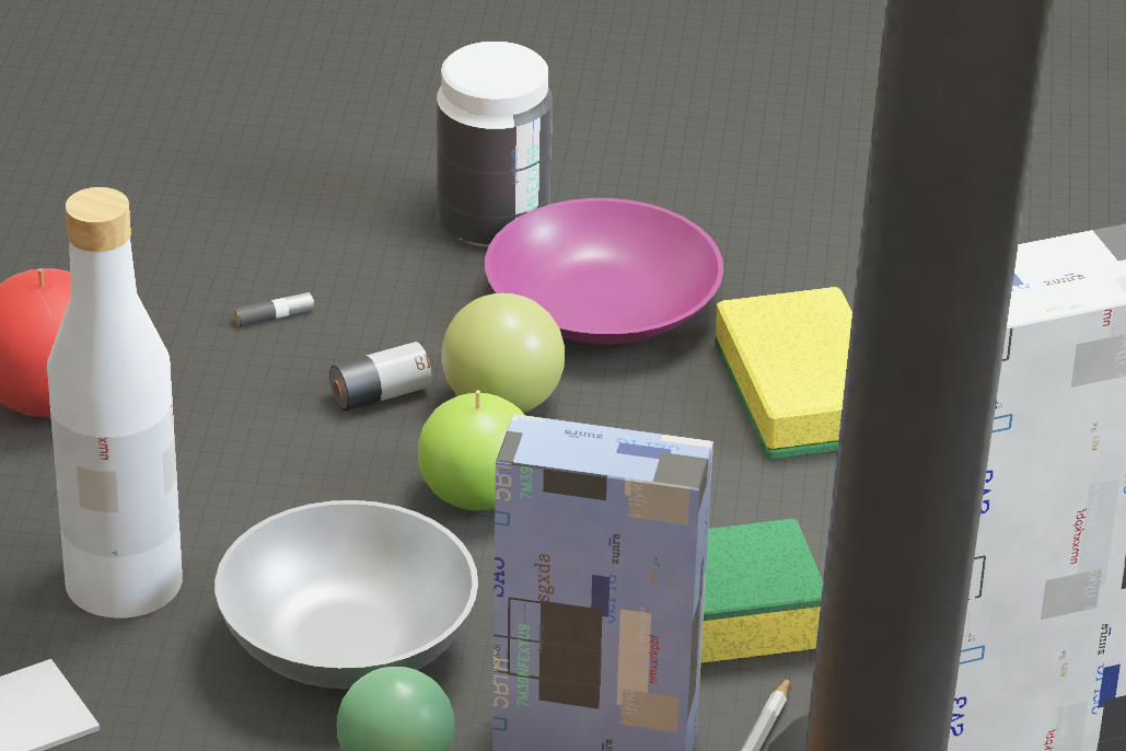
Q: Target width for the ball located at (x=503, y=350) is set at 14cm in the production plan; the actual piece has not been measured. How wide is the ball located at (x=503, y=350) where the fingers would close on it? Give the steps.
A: Distance from the camera ≈ 195.9 cm
Edges: (446, 334), (562, 365)
Size in pixels = √((562 − 446)² + (365 − 334)²) = 120 px
Focal length ≈ 3660 px
True size = distance from the camera × size in pixels / focal length = 195.9 × 120 / 3660 = 6.4 cm
